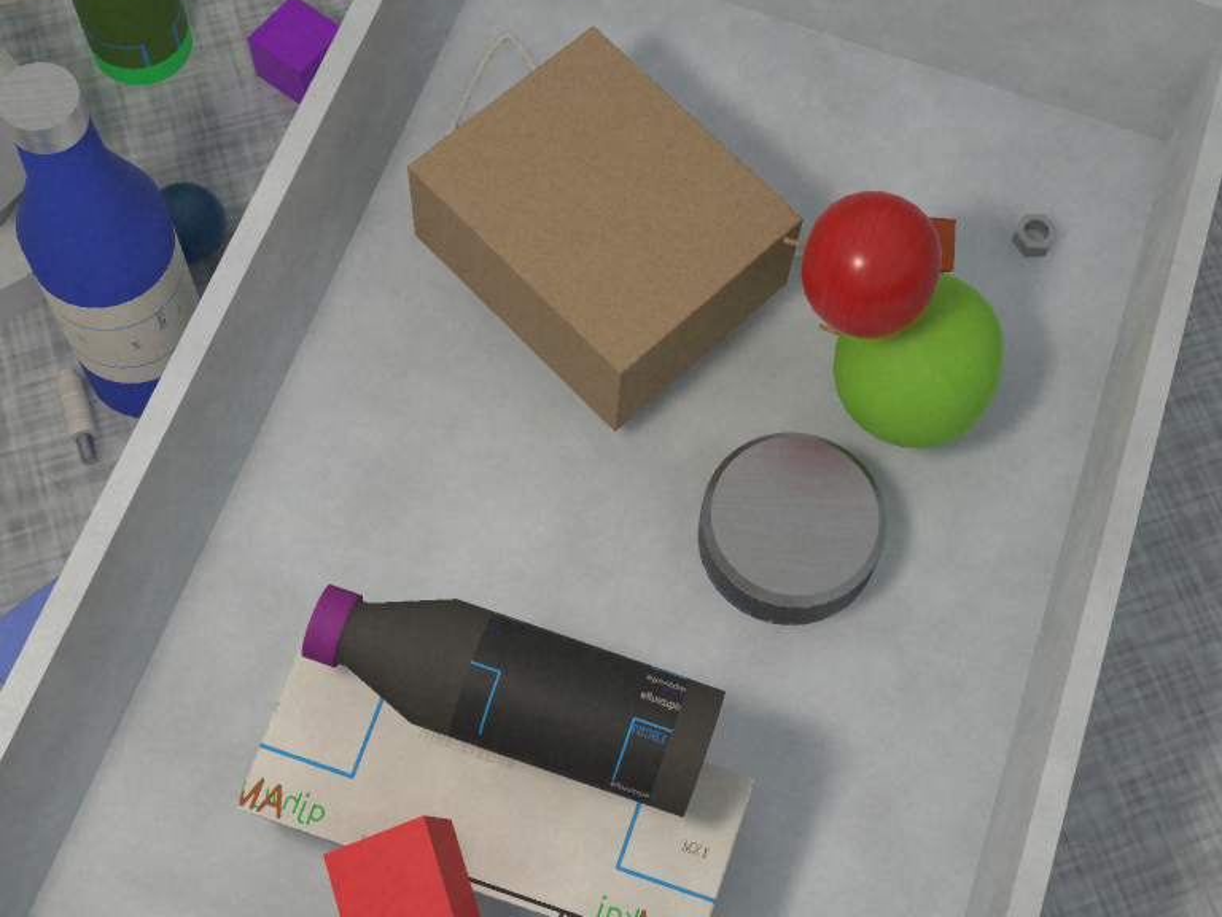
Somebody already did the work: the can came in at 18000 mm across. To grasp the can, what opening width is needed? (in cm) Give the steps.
18000 mm can't be right, so I'll go by the picture.
Distance from the camera ≈ 89.6 cm
Edges: (701, 503), (879, 554)
Apparent size = sqrt((879 - 701)^2 + (554 - 503)^2) = 185 px
Focal length ≈ 1980 px
True size = distance from the camera * apparent size / focal length = 89.6 * 185 / 1980 = 8.4 cm
